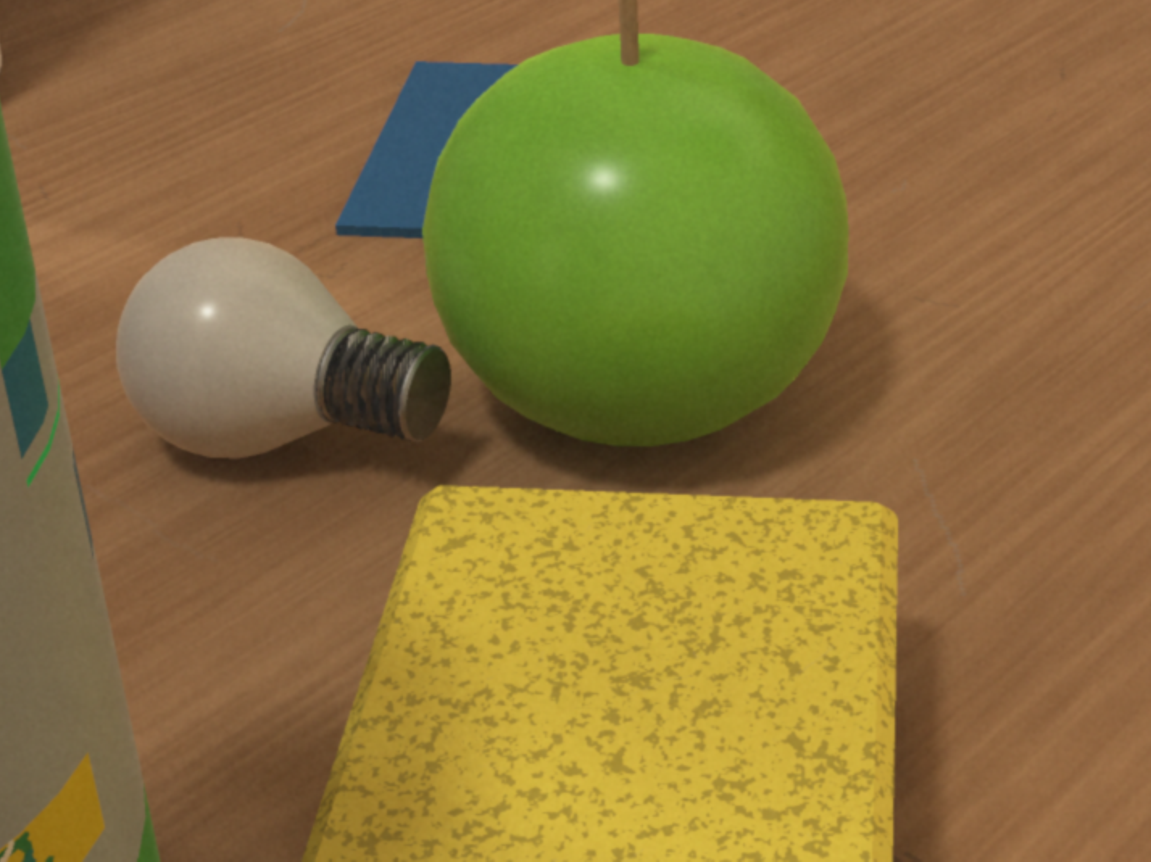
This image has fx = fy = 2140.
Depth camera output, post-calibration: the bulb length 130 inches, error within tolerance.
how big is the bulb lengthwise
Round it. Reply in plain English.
That 130 inches doesn't fit this picture. I'd estimate 2 inches.

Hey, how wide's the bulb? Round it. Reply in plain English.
Looks like 1 inch.

